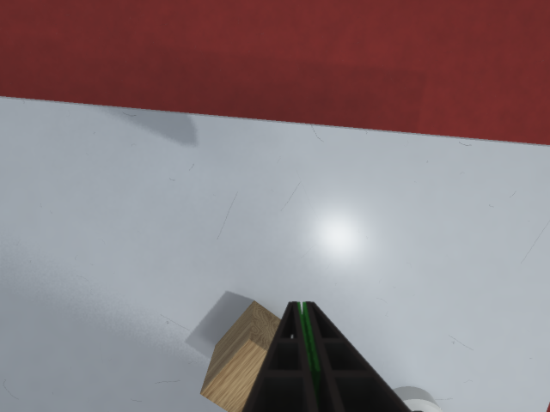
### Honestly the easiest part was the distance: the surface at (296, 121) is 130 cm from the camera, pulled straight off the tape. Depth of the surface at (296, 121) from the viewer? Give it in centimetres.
You said it's 130 centimeters.

